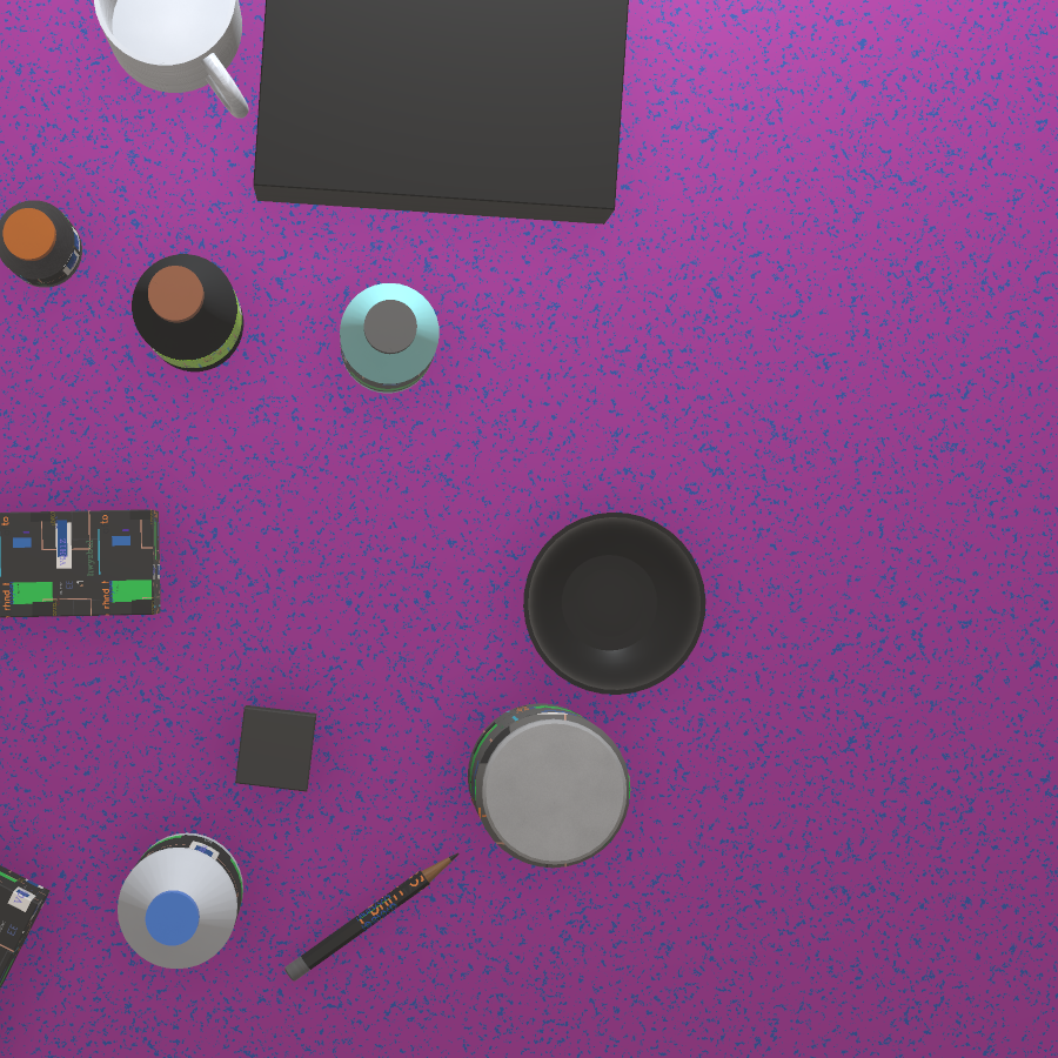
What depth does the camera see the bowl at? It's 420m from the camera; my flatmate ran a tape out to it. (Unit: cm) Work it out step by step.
420m can't be right, so I'll go by the picture.
Actual span ≈ 10.9 cm
Opposite edges: (523, 603), (704, 603)
Span in the image = 704 − 523 = 181 px
Focal length ≈ 3380 px
Distance from the camera = focal length × actual span ÷ span in the image = 3380 × 10.9 ÷ 181 = 203.5 cm
